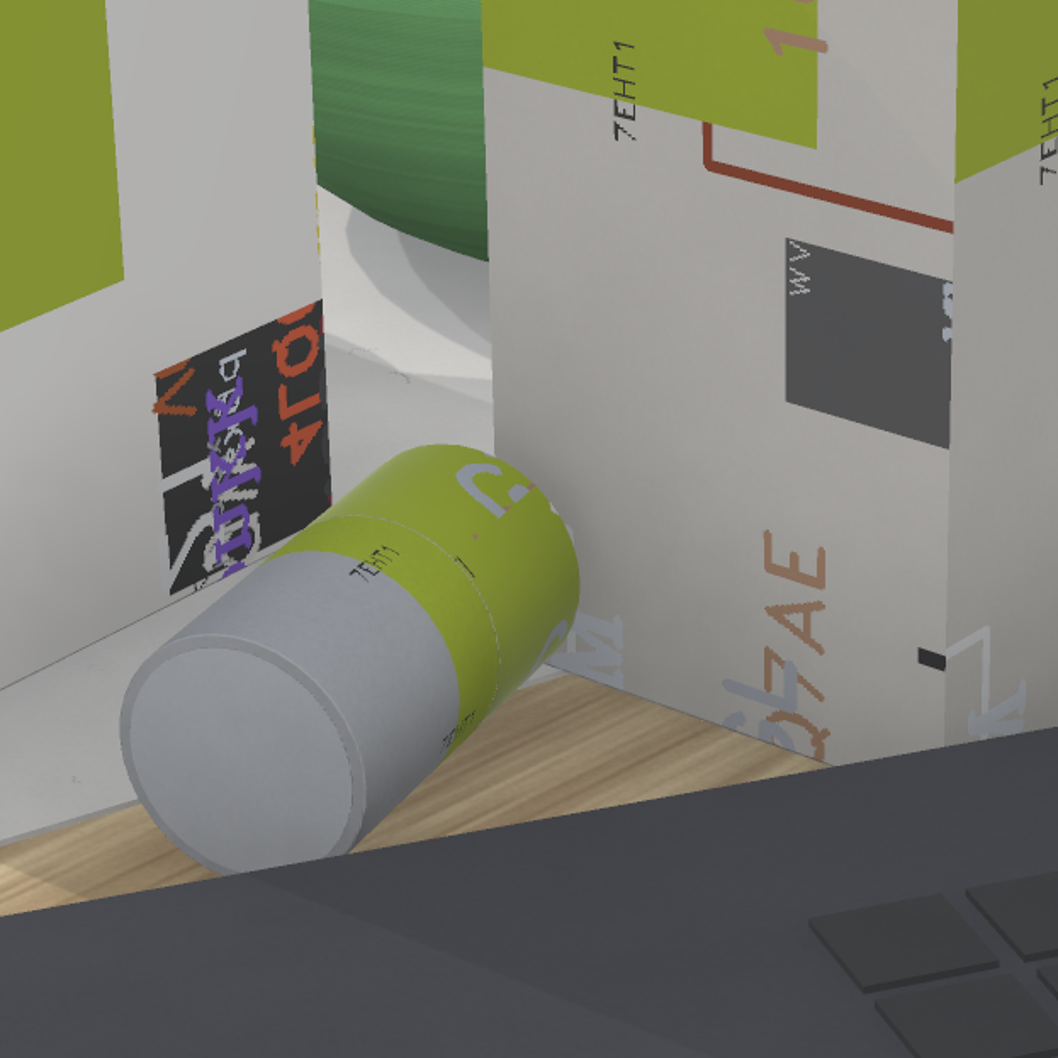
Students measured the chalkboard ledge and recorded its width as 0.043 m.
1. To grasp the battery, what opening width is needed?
About 0.032 m.
